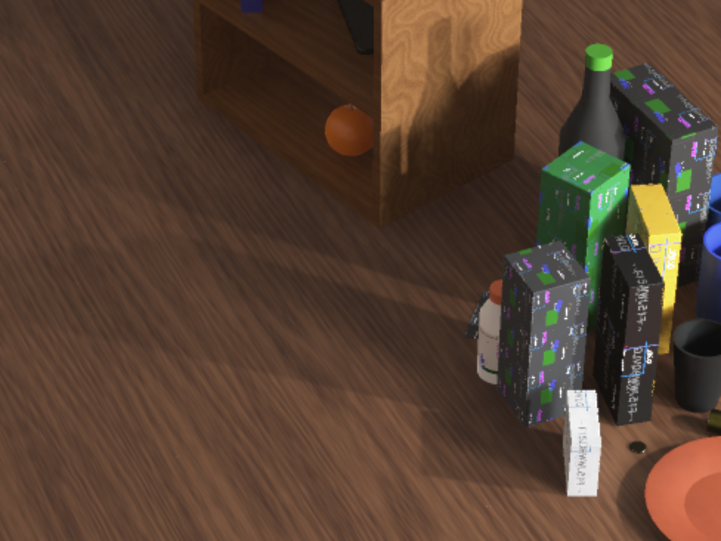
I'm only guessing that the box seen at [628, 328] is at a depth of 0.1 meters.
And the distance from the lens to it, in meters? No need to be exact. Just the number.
2.6
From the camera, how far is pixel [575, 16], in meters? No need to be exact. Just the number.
3.3
